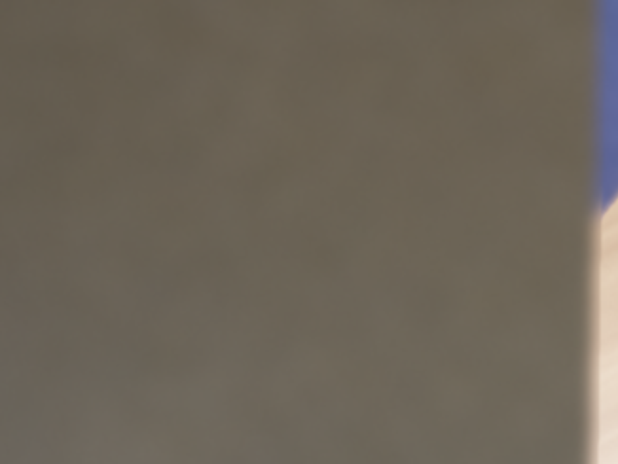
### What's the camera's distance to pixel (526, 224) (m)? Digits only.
0.003

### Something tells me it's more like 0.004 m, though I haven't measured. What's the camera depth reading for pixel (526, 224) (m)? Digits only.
0.003

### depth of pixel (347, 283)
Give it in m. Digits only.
0.003

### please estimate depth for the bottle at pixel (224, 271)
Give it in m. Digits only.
0.003

